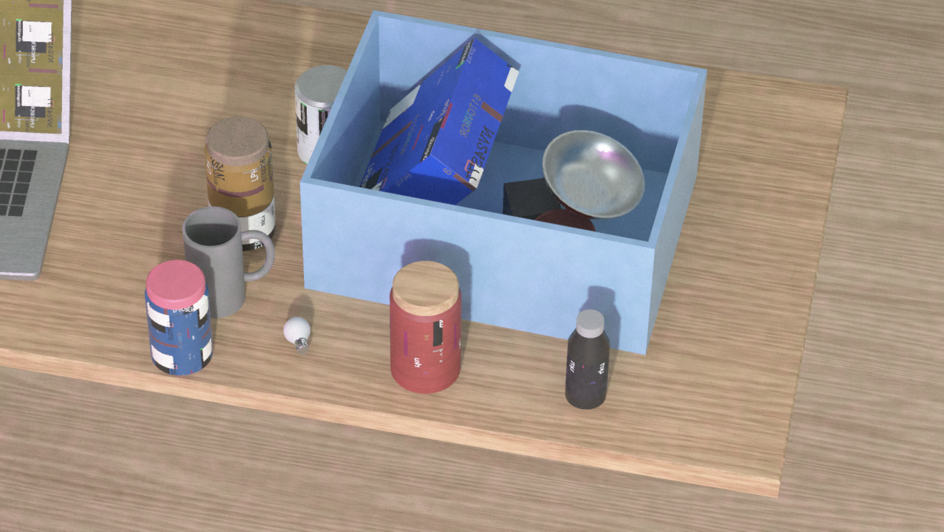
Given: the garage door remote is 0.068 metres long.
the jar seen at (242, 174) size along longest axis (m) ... 0.13
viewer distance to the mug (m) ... 3.1
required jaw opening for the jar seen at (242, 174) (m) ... 0.07
